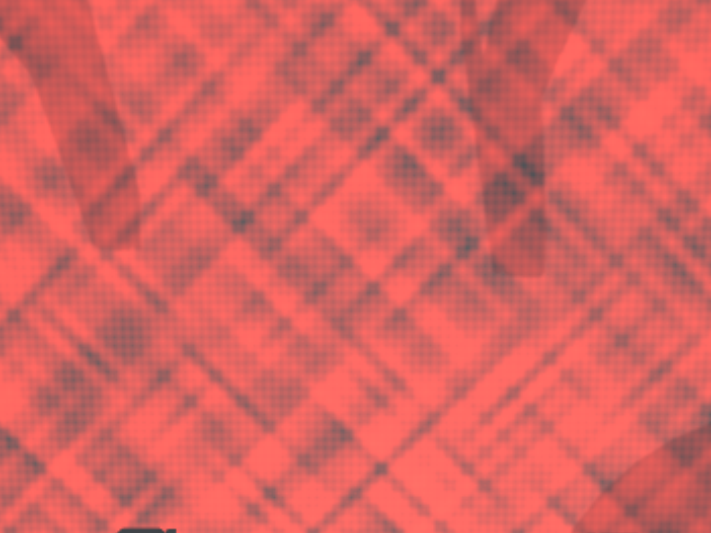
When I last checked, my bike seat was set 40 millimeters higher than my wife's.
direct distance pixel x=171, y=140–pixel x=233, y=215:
18 millimeters
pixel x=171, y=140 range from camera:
131 millimeters
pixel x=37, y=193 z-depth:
131 millimeters
